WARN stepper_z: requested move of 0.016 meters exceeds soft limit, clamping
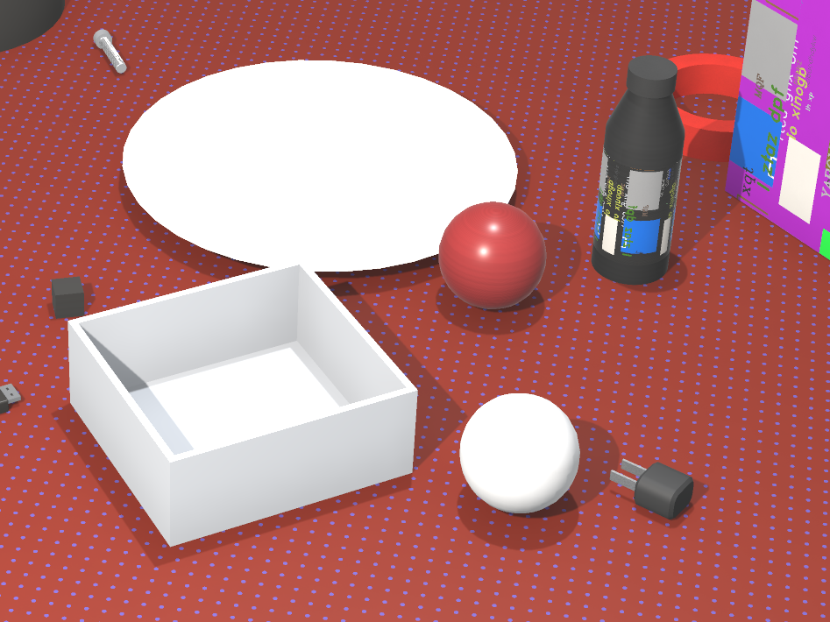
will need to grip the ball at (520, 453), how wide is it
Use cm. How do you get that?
Depth: about 141.4 cm
Edge pixels: (466, 479), (572, 426)
Size in the image = sqrt((572 - 466)^2 + (479 - 426)^2) = 119 px
Focal length: about 2570 px
Actual size = depth * size in the image / focal length = 141.4 * 119 / 2570 = 6.5 cm
